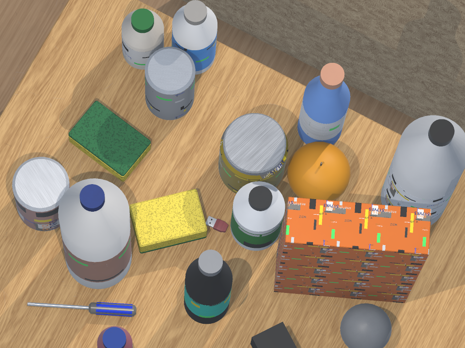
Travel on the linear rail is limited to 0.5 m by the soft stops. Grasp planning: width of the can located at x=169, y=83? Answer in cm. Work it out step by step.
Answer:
Depth ≈ 292.1 cm
Edge pixels: (145, 83), (194, 83)
Size in the image = 194 - 145 = 49 px
Focal length ≈ 2240 px
Physical size = depth * size in the image / focal length = 292.1 * 49 / 2240 = 6.4 cm
